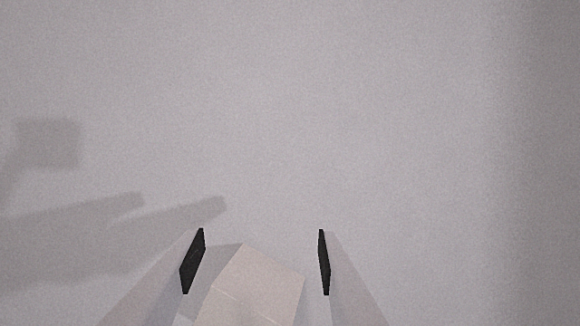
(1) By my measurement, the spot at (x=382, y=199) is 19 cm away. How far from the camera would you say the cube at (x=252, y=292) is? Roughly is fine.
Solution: Approximately 18 cm.
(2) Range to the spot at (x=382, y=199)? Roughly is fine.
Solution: 19 cm.
